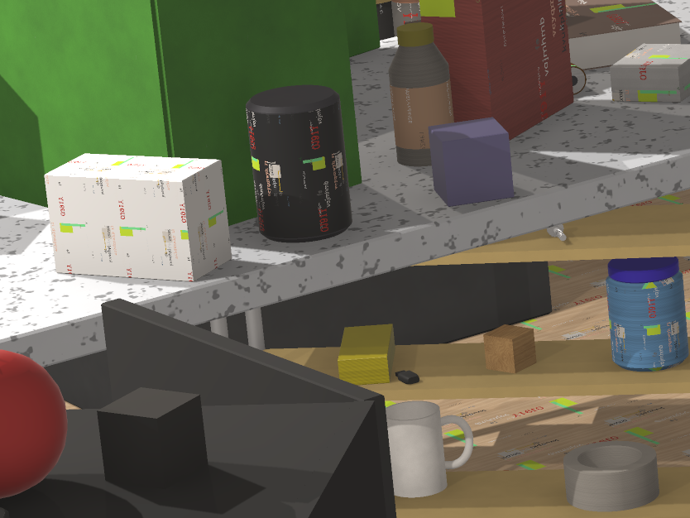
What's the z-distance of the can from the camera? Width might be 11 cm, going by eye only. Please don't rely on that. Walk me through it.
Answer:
True size ≈ 7.2 cm
Edge pixels: (253, 168), (345, 159)
Size in pixels = sqrt((345 - 253)^2 + (168 - 159)^2) = 92 px
Focal length ≈ 3810 px
Distance from the camera = focal length * true size / size in pixels = 3810 * 7.2 / 92 = 298.2 cm
